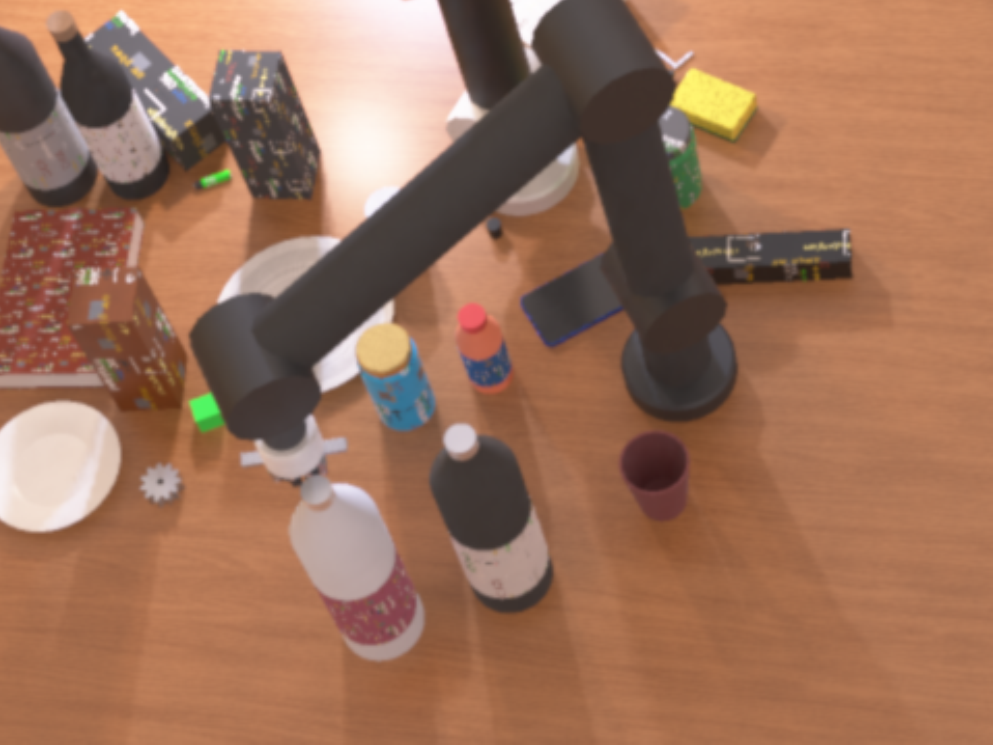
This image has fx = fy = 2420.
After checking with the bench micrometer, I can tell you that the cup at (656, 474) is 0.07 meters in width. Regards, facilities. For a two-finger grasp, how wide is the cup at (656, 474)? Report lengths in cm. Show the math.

Actual size = 7.0 cm (your figure)
No estimate is needed, so the answer is 7.0 cm.
